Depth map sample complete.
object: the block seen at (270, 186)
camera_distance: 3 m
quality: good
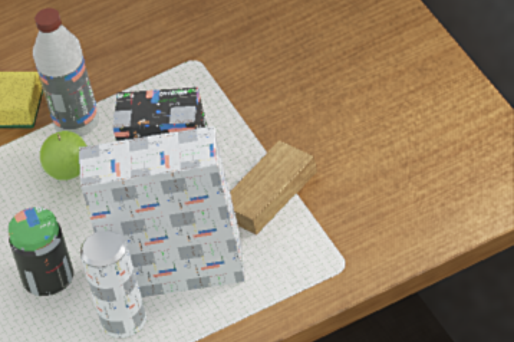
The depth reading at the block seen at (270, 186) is 3 m.
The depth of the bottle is 3.1 m.
